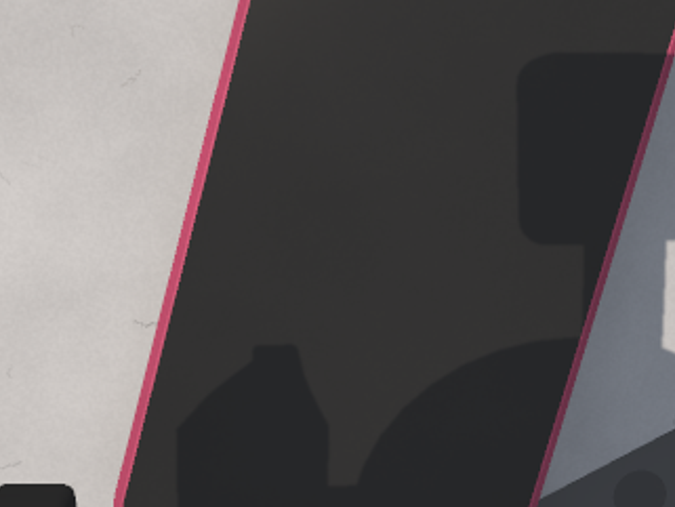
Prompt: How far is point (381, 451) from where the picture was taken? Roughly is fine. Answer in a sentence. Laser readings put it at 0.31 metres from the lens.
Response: The camera is separated from point (381, 451) by 0.31 metres.

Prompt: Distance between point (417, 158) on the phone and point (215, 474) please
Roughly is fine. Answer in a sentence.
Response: Point (417, 158) on the phone and point (215, 474) are 0.1 metres apart.

